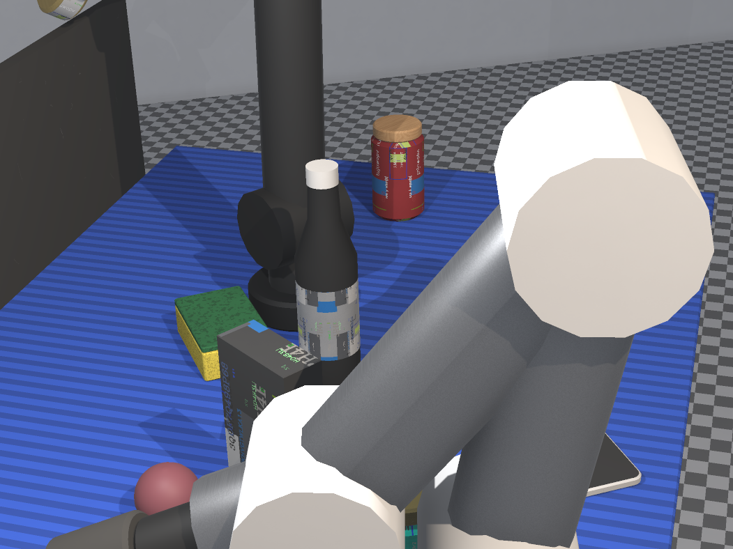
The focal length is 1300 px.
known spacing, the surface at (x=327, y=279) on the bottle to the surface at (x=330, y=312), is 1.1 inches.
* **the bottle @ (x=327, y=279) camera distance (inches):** 37
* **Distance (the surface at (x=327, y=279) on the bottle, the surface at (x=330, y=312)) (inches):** 1.1
